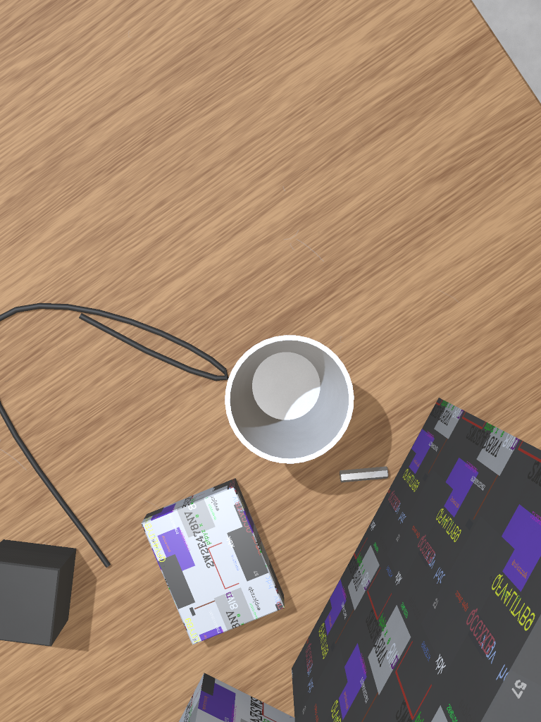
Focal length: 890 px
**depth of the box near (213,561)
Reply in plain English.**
The z-distance from the camera to the box near (213,561) is 60.3 cm.

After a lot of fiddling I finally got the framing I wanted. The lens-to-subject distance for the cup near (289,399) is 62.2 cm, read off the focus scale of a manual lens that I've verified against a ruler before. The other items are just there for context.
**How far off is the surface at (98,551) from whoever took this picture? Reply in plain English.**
The surface at (98,551) sits 62.8 cm from the camera.

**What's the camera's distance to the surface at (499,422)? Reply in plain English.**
The surface at (499,422) has a depth from the camera of 62.7 cm.

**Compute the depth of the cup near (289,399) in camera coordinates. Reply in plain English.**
The distance from the camera to the cup near (289,399) is 62.2 cm.

